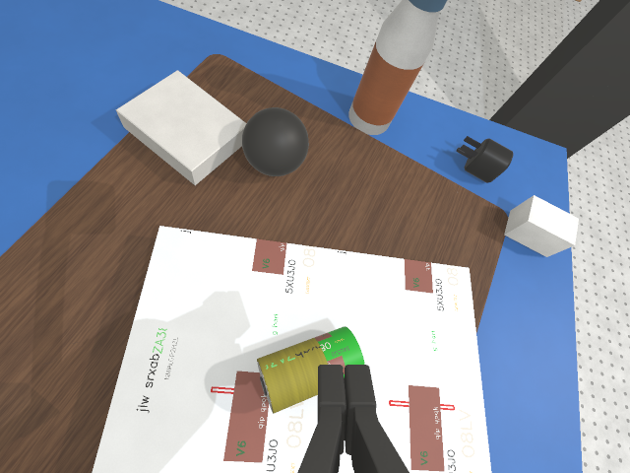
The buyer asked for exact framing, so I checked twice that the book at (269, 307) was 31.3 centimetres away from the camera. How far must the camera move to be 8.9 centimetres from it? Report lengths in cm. 22.4 centimetres
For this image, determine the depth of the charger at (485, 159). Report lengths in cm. ~42.4 centimetres
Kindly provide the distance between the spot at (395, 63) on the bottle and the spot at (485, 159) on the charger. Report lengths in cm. ~16.4 centimetres
